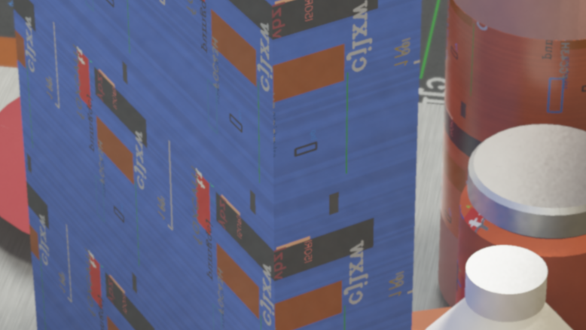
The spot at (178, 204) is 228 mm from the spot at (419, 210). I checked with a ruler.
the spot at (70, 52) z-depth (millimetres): 753
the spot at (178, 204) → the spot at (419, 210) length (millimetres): 228
